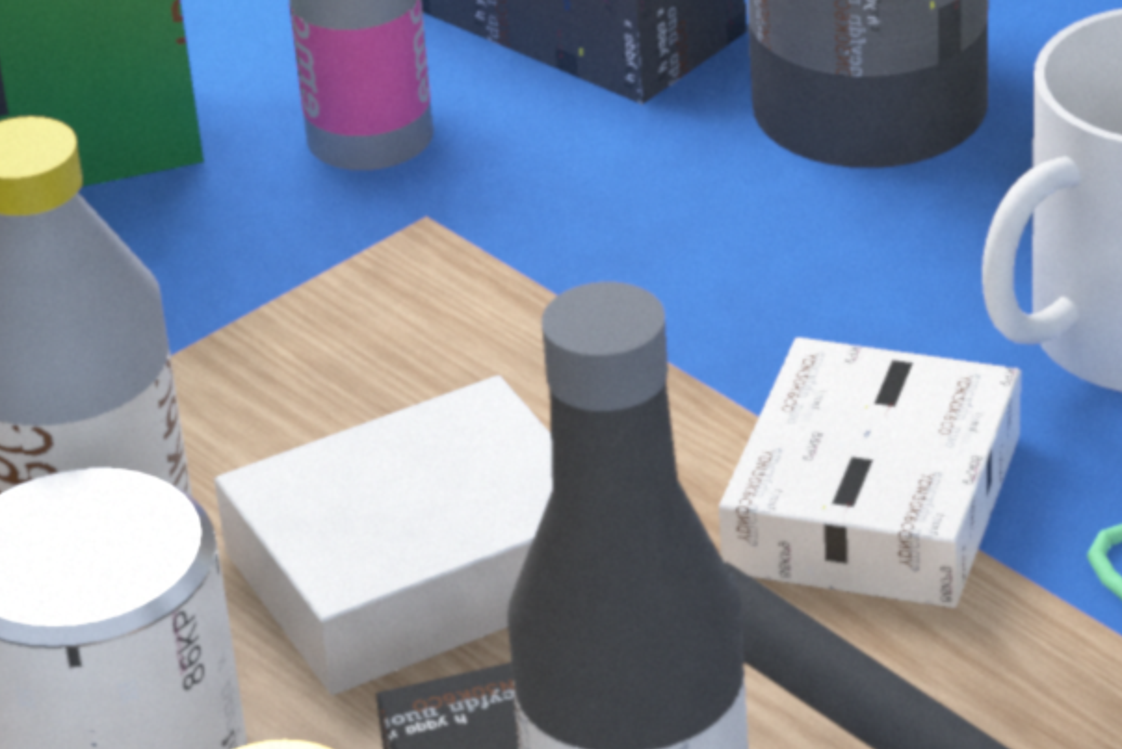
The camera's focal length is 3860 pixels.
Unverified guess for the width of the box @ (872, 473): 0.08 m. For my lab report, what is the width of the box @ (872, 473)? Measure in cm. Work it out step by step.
Distance from the camera ~ 122.1 cm
Endpoints: (745, 451), (998, 490)
Span in pixels = sqrt((998 - 745)**2 + (490 - 451)**2) = 256 px
Real span = distance from the camera * span in pixels / focal length = 122.1 * 256 / 3860 = 8.1 cm
